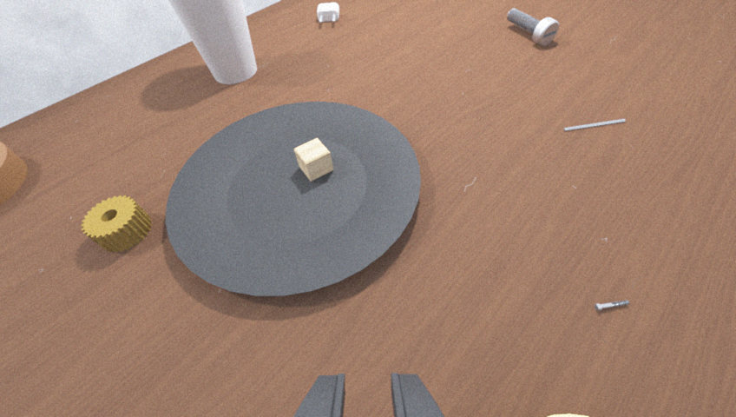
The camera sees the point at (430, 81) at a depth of 41.1 centimetres.
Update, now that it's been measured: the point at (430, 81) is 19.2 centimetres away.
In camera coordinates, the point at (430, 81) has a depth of 19.2 centimetres.
